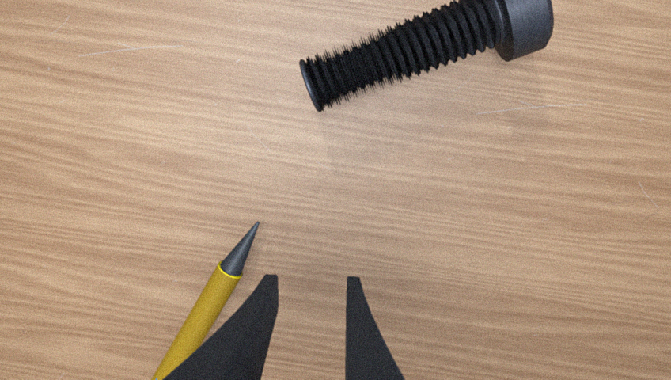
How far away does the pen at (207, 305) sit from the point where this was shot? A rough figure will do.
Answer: 20 centimetres
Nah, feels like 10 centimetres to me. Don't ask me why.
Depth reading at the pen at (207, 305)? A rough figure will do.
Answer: 20 centimetres
